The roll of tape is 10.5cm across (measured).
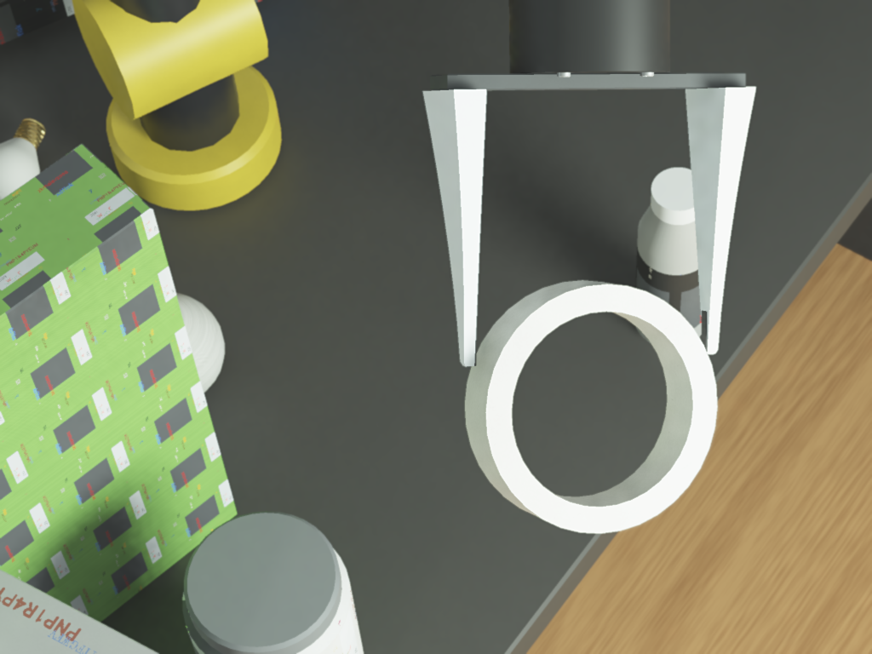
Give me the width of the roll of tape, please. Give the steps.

Actual size = 10.5 cm (given)
No estimate is needed, so the answer is 10.5 cm.
